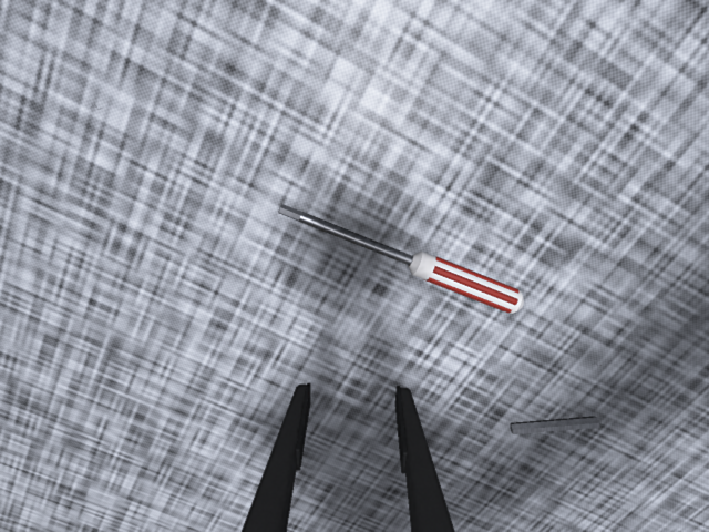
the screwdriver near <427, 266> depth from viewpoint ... 20.8 cm
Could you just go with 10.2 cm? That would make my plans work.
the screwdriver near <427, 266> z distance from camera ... 20.8 cm
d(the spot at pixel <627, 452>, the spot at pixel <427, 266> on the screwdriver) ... 17.6 cm
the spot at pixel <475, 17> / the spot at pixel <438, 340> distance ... 15 cm
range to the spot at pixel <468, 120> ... 19.3 cm
